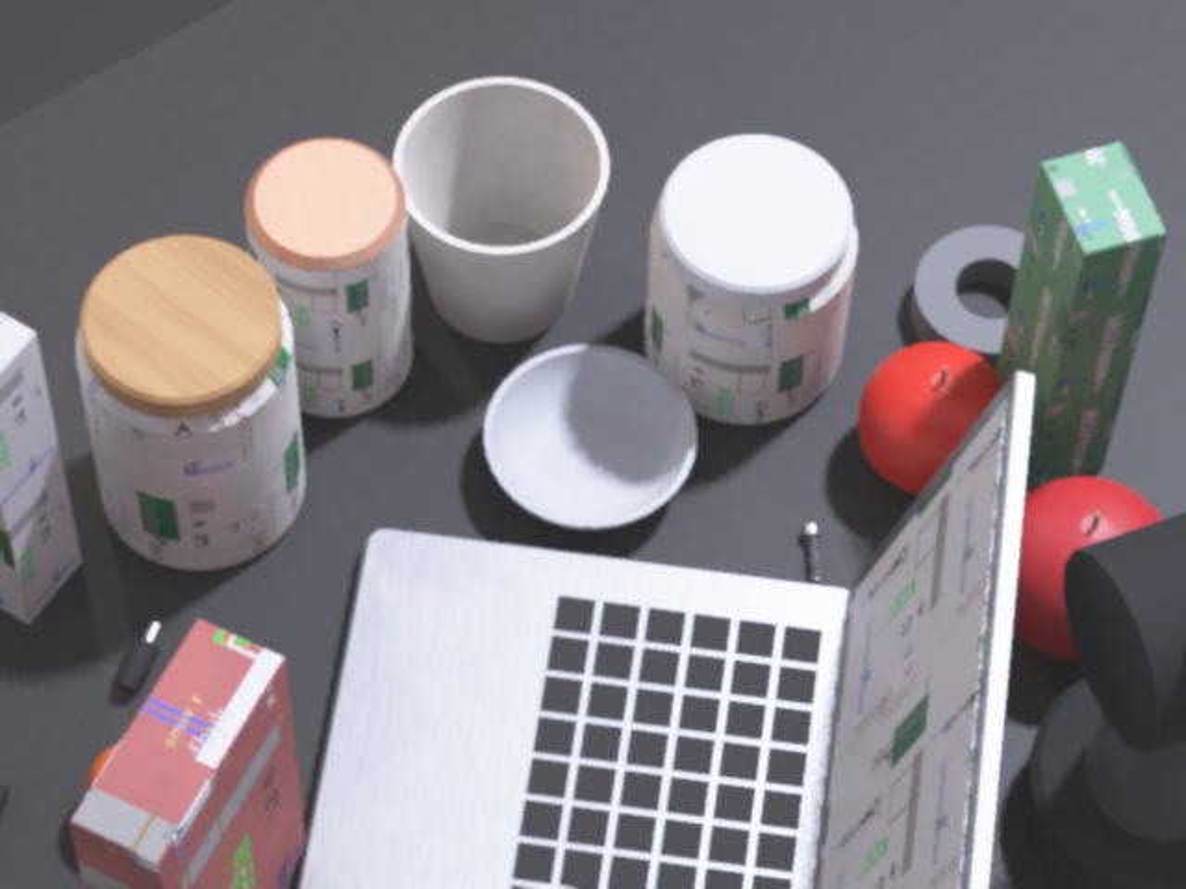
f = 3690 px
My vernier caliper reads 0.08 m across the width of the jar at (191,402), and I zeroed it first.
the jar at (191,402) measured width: 0.08 m.
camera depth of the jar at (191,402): 1.36 m.
